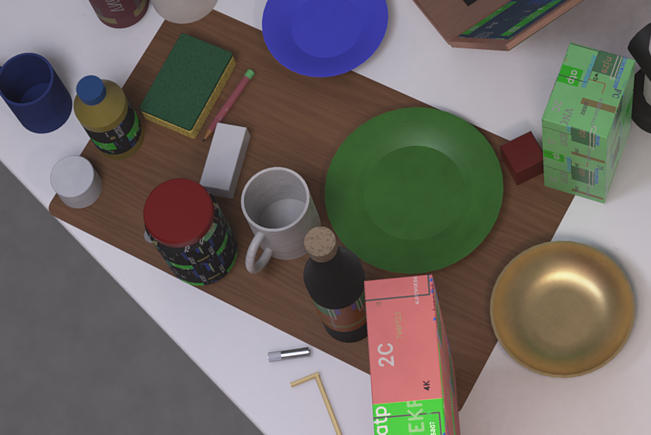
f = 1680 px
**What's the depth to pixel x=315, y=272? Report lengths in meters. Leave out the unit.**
1.6

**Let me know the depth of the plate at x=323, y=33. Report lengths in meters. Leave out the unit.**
1.9

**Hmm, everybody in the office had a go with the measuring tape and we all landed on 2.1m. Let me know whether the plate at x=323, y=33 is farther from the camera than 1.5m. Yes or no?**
yes

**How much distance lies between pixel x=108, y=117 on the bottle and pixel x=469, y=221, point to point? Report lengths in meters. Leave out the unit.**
0.4

